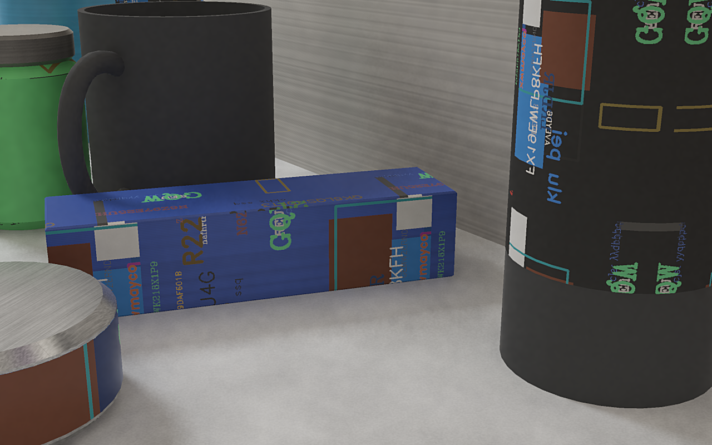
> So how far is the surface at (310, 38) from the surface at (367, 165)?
About 3.5 inches.
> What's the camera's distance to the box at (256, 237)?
About 14.4 inches.
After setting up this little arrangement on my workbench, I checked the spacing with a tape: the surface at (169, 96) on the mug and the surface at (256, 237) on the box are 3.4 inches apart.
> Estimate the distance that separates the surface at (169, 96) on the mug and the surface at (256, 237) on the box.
Straight line: 3.4 inches.
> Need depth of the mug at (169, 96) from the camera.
16.4 inches.
